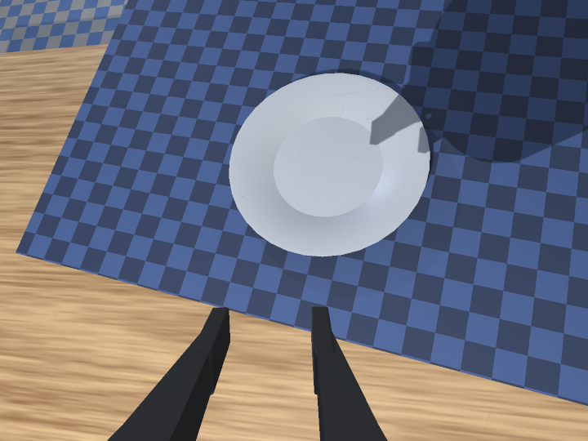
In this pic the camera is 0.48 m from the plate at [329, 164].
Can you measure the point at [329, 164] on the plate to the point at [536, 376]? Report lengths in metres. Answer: 0.285
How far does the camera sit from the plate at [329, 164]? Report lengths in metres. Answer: 0.48
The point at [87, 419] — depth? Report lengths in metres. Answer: 0.453
